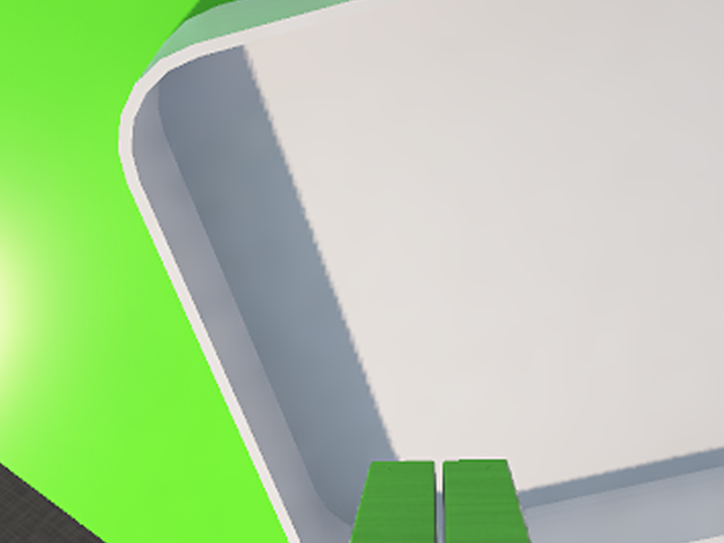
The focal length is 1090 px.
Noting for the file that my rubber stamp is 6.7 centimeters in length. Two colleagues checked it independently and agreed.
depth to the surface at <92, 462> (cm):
44.7
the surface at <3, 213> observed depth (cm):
39.3
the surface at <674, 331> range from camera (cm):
39.9
